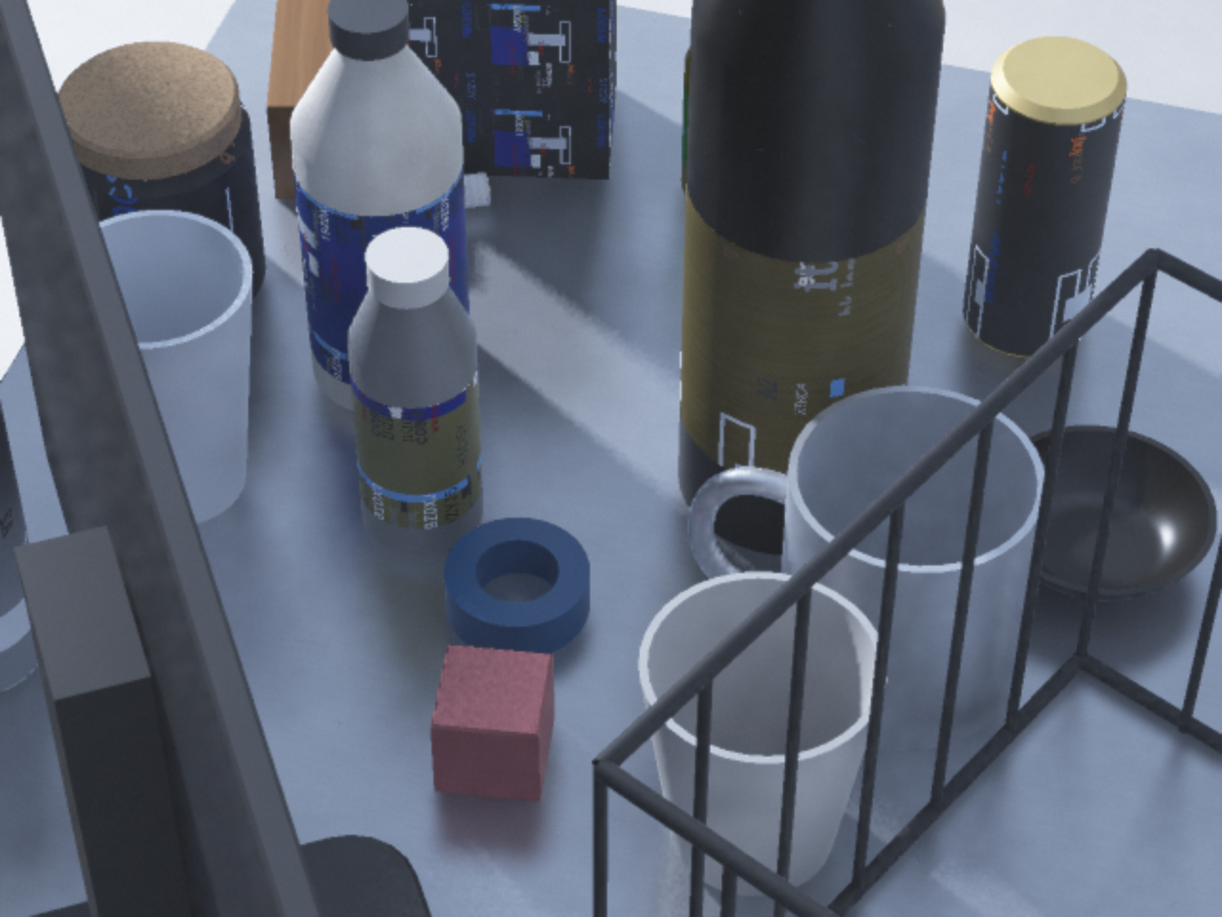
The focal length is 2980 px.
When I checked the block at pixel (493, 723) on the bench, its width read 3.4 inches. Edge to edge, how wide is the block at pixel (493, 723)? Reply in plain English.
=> In reality, the block at pixel (493, 723) is 3.4 inches wide.
